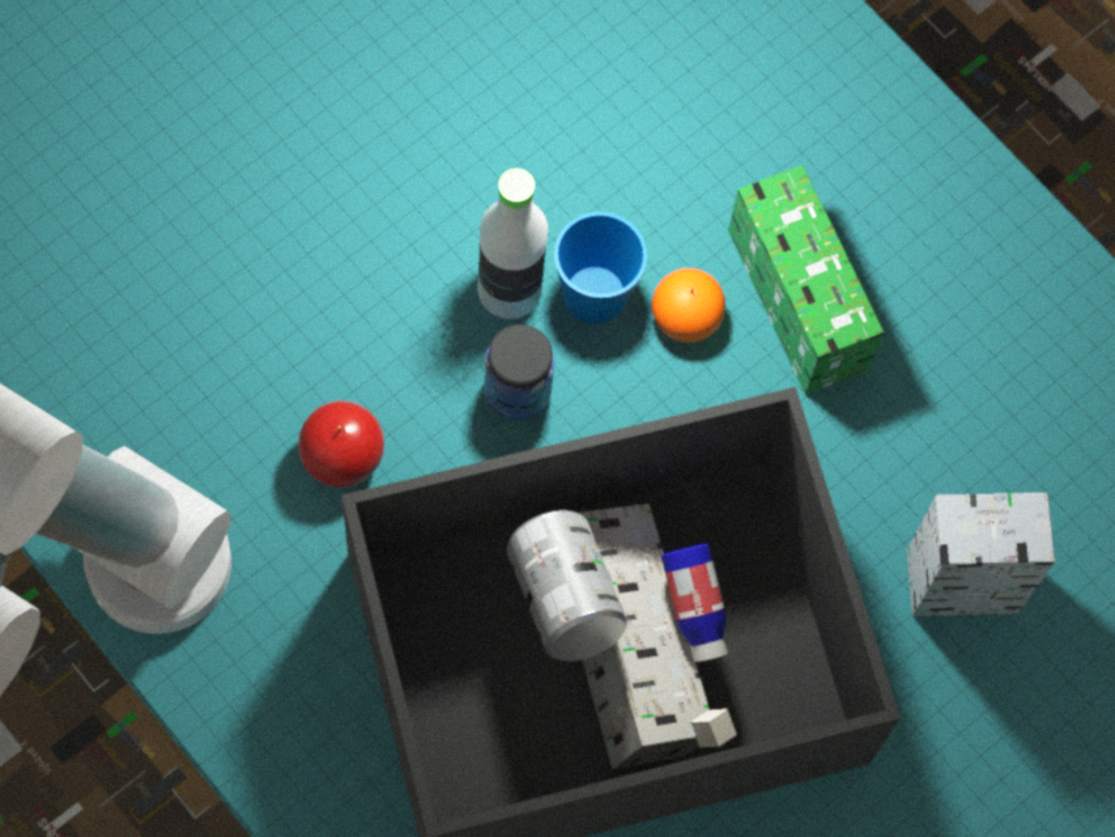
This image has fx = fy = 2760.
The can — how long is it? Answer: ~0.13 m
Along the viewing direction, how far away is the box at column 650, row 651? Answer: ~2.37 m
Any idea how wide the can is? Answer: ~0.07 m
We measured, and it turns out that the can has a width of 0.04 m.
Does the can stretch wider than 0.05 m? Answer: no
